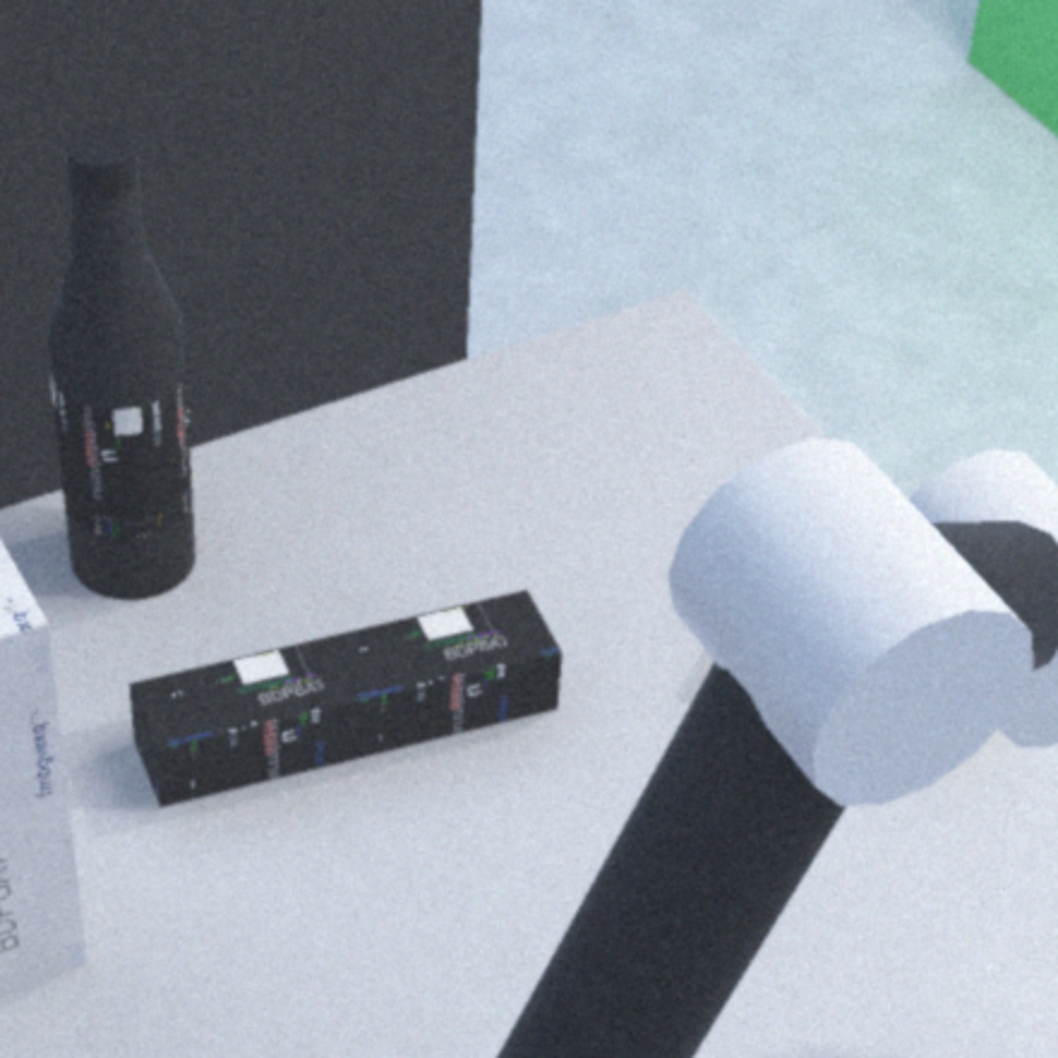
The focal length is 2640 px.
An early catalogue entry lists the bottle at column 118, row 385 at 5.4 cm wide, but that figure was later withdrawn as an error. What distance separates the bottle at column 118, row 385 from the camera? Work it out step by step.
Actual size: about 5.7 cm
Edge pixels: (52, 368), (183, 355)
Size in the image = sqrt((183 - 52)^2 + (368 - 355)^2) = 132 px
Depth = focal length * actual size / size in the image = 2640 * 5.7 / 132 = 114.0 cm
